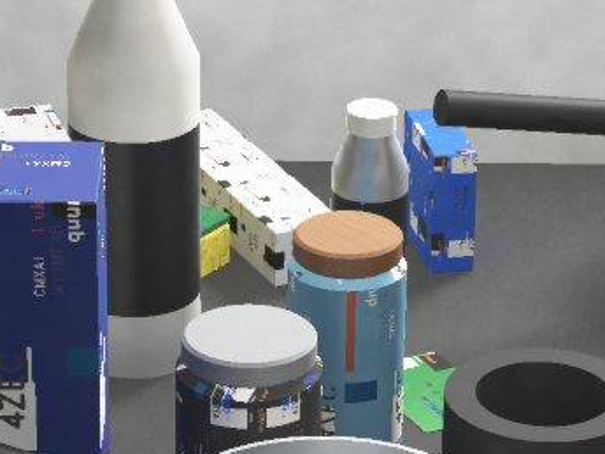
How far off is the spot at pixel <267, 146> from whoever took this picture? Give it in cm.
I'd estimate 233cm.
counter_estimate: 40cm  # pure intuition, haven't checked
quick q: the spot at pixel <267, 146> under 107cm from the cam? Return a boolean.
False
